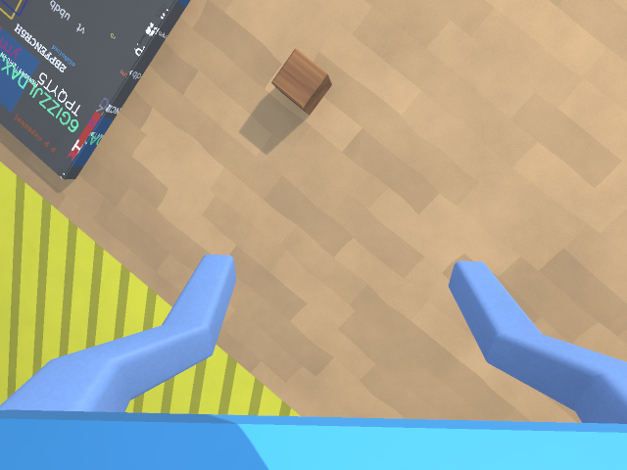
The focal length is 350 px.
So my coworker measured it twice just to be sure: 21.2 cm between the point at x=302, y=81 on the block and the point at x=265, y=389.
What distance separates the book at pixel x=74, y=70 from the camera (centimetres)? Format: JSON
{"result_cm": 23.4}
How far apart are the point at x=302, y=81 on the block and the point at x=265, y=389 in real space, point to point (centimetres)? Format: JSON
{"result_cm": 21.2}
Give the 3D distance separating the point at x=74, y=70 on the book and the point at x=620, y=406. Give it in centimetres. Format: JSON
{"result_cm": 30.6}
